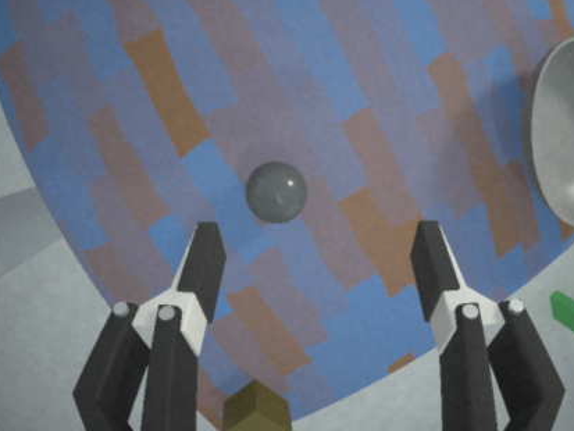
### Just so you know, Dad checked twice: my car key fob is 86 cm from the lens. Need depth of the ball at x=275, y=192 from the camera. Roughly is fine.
20 cm

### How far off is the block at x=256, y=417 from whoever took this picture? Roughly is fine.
24 cm

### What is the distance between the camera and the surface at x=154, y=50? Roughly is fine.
21 cm

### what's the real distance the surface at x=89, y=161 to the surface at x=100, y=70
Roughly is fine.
7 cm

